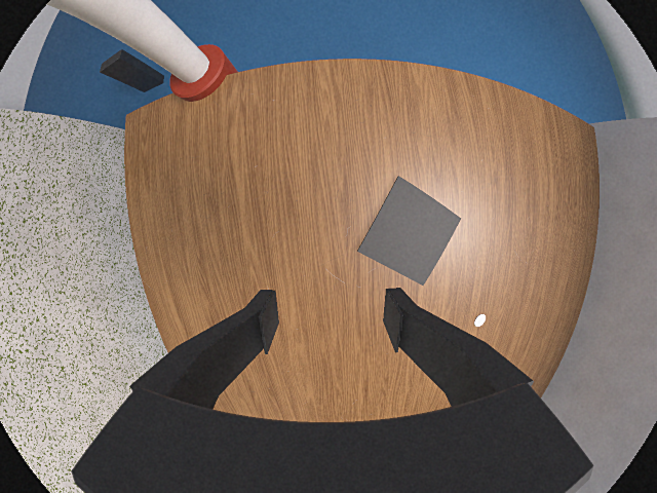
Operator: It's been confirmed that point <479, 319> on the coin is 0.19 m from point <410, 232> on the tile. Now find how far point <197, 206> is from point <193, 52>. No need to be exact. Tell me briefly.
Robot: I get 0.18 m.
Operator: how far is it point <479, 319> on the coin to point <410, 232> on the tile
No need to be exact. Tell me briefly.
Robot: From what you told me, 0.19 m.
